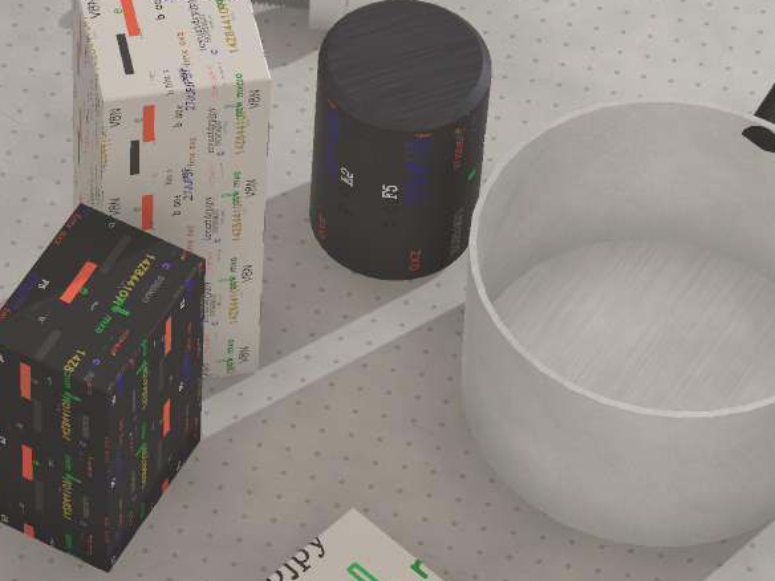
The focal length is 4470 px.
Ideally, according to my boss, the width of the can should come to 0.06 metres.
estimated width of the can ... 0.07 metres
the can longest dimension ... 0.13 metres
